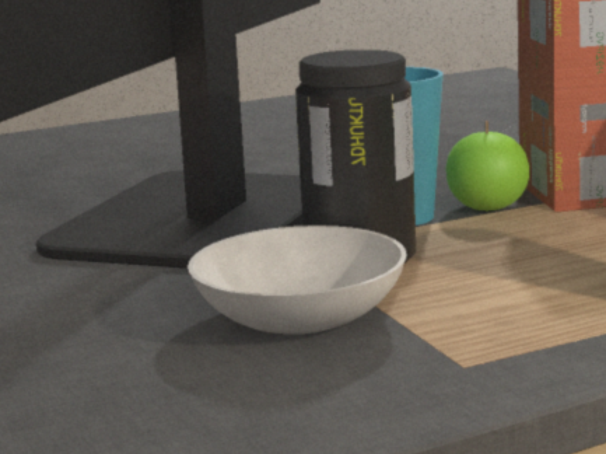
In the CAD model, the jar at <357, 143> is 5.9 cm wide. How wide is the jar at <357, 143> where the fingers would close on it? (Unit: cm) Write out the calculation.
Physical span: about 5.9 cm, as given
Answer: 5.9 cm
